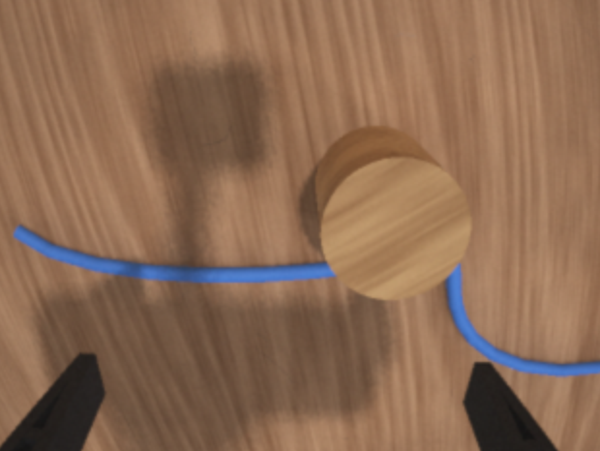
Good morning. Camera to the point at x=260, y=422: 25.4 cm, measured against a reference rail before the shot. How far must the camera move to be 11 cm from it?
14.4 cm.
